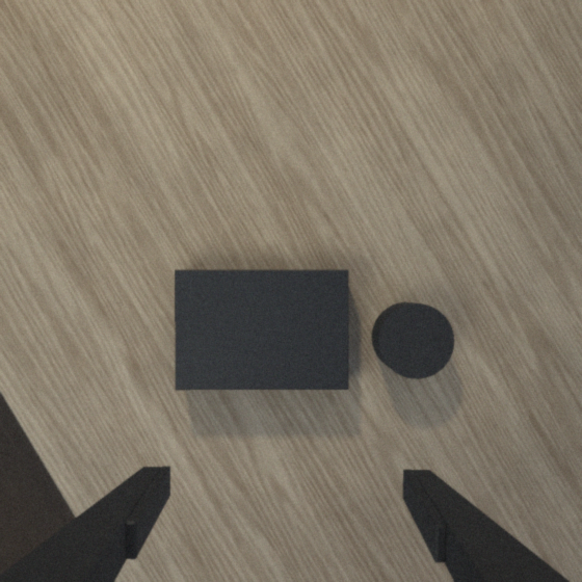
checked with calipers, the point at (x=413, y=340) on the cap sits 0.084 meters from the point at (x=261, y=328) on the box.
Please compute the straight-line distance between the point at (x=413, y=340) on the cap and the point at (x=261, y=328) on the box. 0.084 meters
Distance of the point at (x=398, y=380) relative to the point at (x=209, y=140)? approximately 0.183 meters
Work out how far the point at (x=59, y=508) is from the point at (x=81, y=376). approximately 1.118 meters
